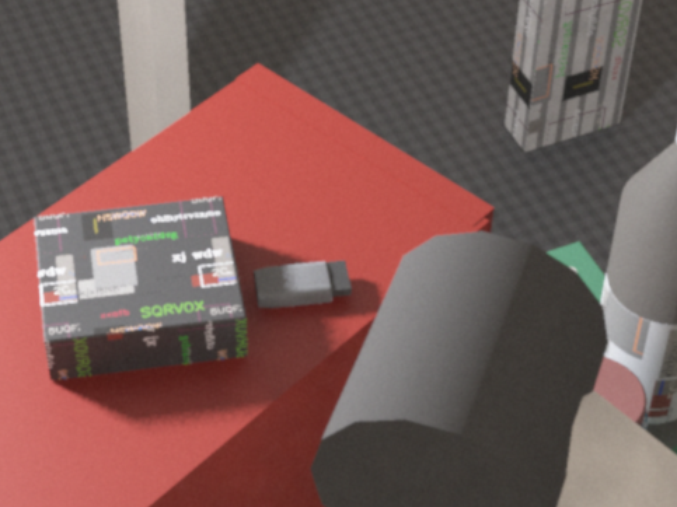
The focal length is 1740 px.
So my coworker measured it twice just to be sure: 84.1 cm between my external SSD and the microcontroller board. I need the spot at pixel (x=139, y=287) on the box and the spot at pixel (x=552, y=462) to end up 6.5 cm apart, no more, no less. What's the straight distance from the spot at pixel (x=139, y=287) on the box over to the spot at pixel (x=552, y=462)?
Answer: 26.7 cm.
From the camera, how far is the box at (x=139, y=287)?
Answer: 77 cm.
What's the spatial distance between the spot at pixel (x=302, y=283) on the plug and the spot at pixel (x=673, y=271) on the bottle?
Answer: 48.5 cm.
